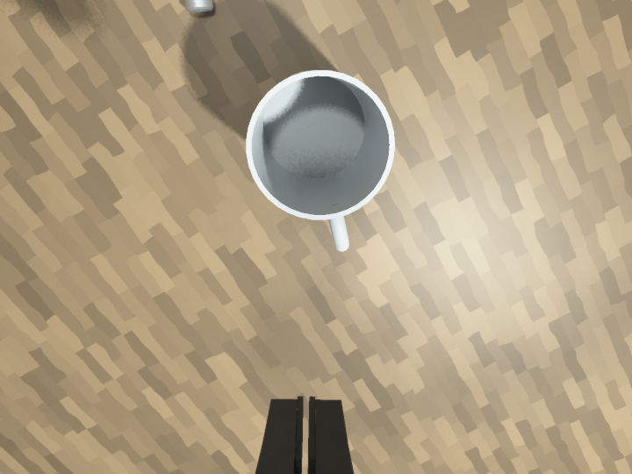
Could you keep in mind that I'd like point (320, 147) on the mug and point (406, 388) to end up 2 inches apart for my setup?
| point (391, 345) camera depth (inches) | 17 |
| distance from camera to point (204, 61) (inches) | 13 |
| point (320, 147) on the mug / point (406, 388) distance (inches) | 9 |
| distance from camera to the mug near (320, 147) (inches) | 14 |
